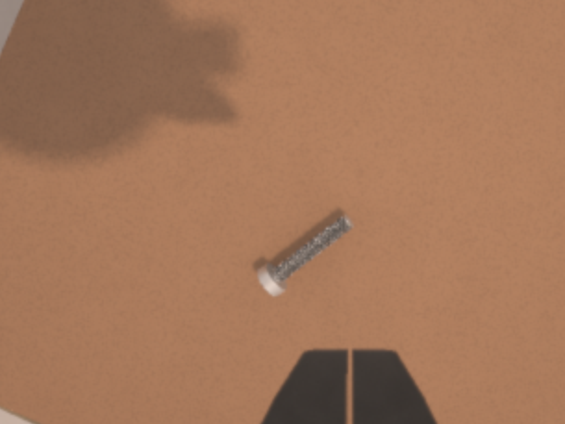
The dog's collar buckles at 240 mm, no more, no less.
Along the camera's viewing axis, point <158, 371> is 283 mm out.
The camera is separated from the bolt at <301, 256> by 254 mm.
